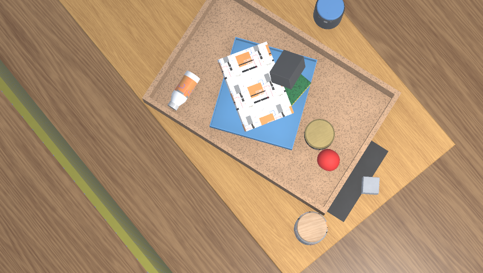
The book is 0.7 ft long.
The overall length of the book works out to 0.7 ft.
